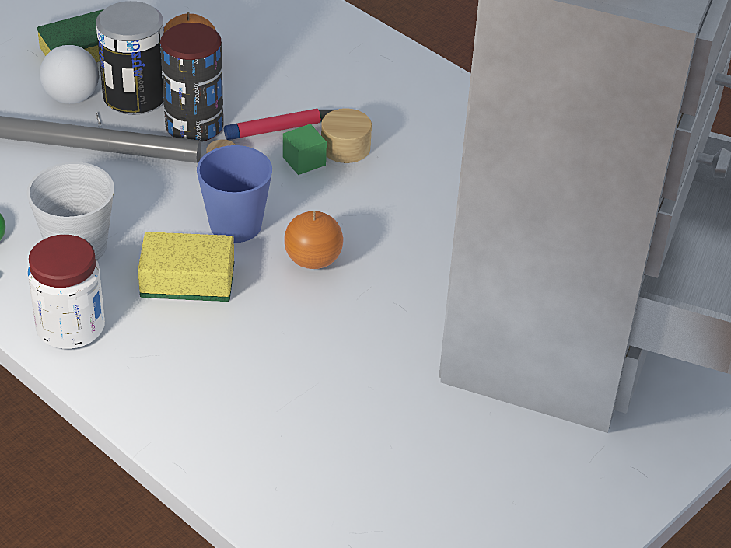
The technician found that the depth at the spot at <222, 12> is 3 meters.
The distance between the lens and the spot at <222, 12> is 3 meters.
